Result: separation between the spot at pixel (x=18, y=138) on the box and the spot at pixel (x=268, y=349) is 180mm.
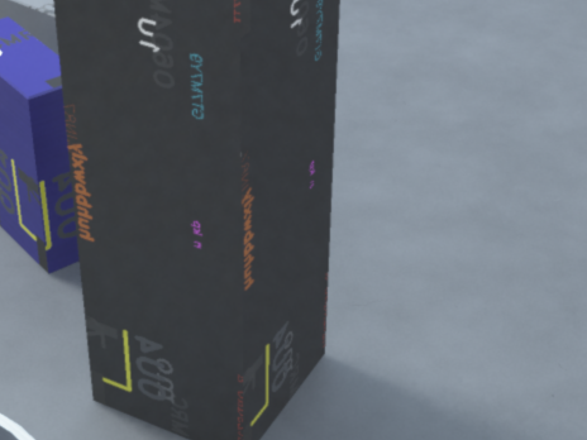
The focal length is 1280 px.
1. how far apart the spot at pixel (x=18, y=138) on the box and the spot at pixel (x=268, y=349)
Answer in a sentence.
The vector from the spot at pixel (x=18, y=138) on the box to the spot at pixel (x=268, y=349) has a length of 180mm.
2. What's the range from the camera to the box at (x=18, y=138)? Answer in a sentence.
In camera coordinates, the box at (x=18, y=138) has a depth of 641mm.
